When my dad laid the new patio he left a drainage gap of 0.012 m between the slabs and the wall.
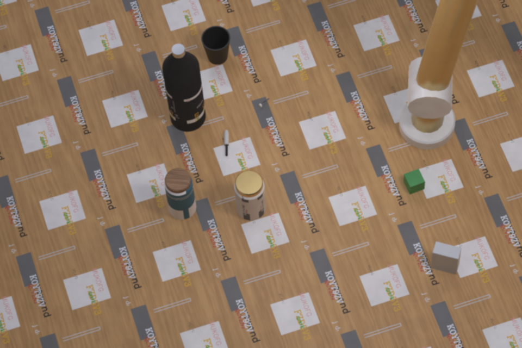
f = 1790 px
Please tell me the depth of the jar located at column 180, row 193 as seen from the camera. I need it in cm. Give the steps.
Actual size ~ 6.5 cm
Opposite edges: (166, 195), (194, 191)
Size in the image = sqrt((194 - 166)**2 + (195 - 191)**2) = 28 px
Distance from the camera = focal length * actual size / size in the image = 1790 * 6.5 / 28 = 415.5 cm
